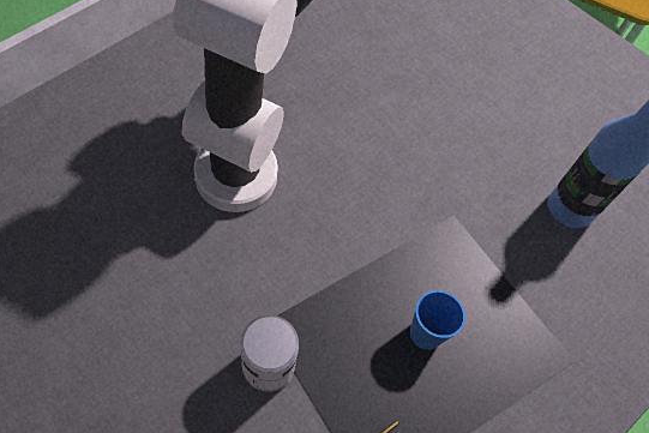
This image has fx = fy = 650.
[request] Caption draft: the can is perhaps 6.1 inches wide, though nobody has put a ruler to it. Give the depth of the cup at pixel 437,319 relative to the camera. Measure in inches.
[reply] 36.8 inches, roughly.
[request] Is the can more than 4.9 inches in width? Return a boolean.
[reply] False
